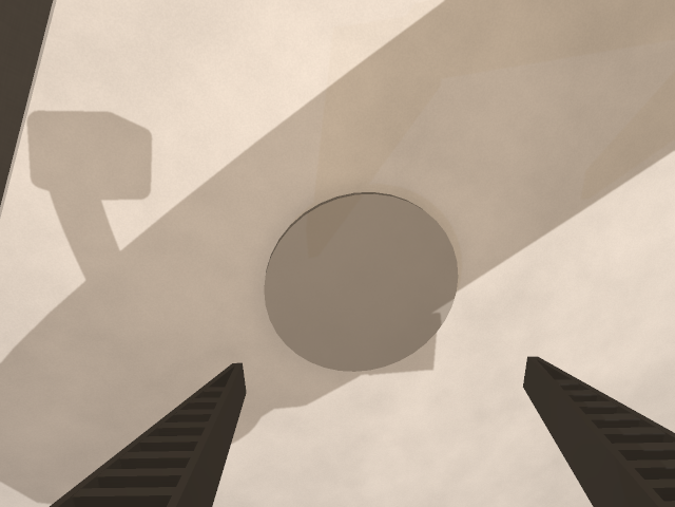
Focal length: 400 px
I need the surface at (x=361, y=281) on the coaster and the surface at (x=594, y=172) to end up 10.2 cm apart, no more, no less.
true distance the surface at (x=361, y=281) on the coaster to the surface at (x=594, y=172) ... 12.5 cm
